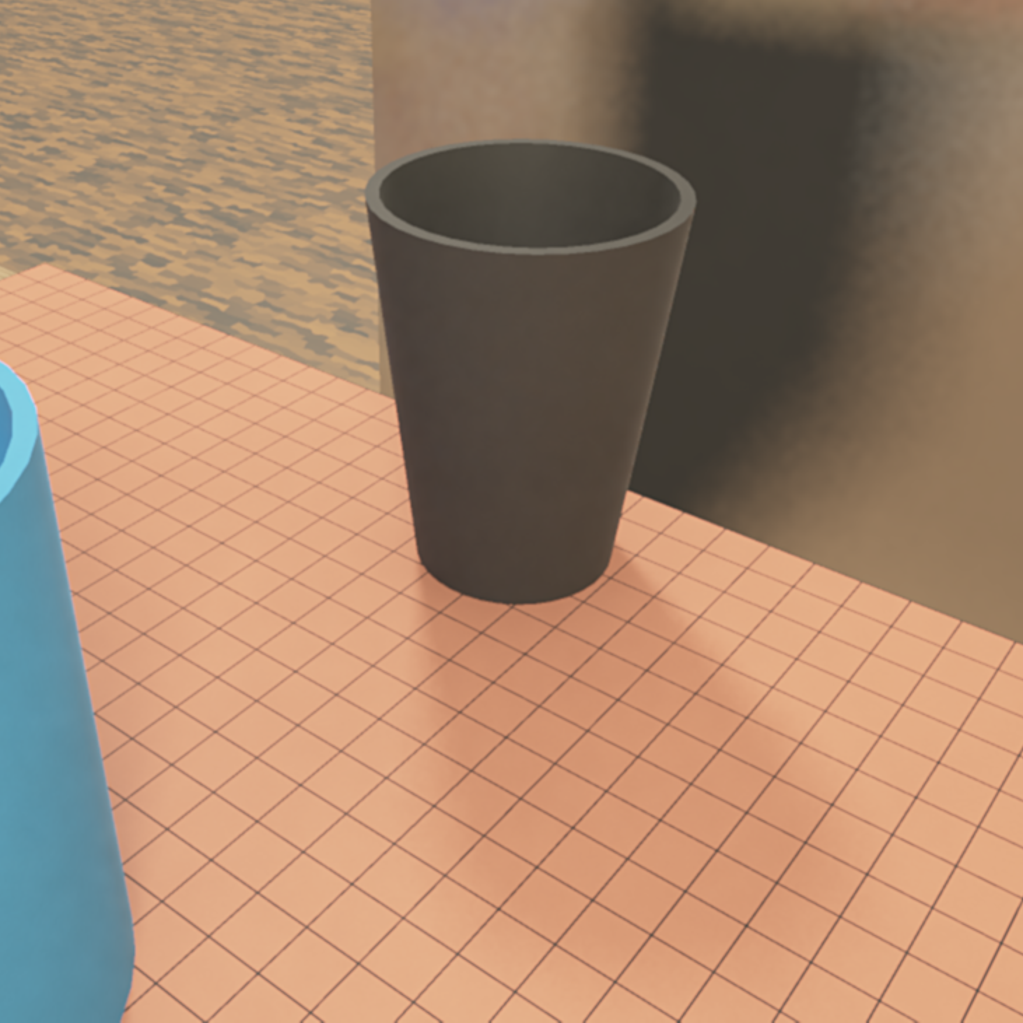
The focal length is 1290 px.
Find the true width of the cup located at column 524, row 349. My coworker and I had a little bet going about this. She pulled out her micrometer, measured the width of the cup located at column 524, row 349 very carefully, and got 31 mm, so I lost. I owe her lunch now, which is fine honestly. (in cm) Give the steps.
Physical size ≈ 3.1 cm (as stated)
Answer: 3.1 cm
